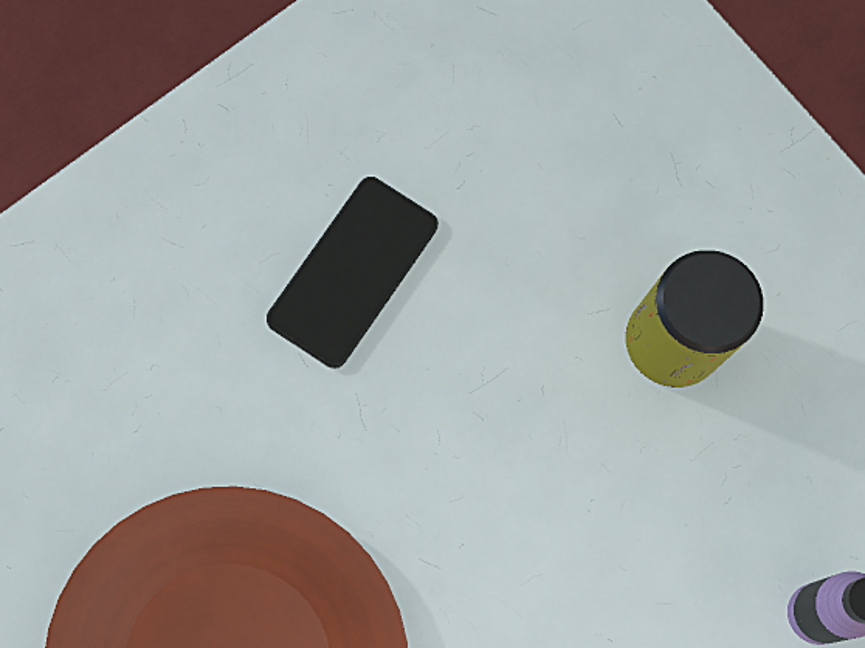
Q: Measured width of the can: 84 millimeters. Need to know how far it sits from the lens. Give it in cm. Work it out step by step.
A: Physical size = 8.4 cm (from the question)
Opposite edges: (657, 283), (729, 355)
Size in the image = √((729 - 657)² + (355 - 283)²) = 102 px
Focal length ≈ 1580 px
Depth = focal length × physical size / size in the image = 1580 × 8.4 / 102 = 130.1 cm
